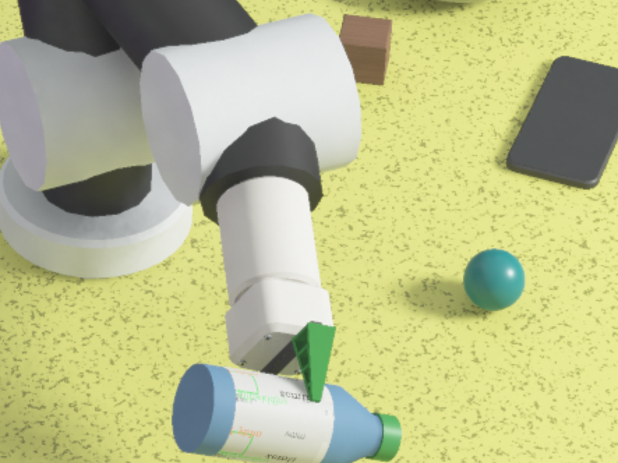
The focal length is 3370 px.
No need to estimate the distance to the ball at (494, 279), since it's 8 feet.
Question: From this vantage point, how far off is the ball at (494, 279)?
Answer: 8 feet

